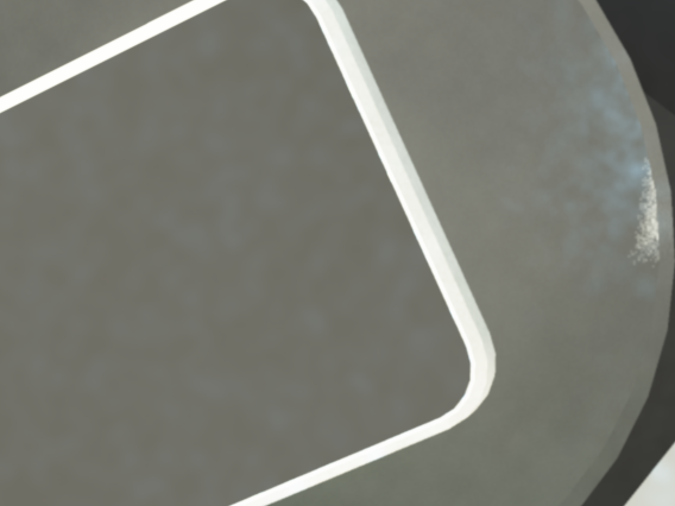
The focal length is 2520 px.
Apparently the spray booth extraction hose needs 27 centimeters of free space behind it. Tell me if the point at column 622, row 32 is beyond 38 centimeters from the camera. Yes
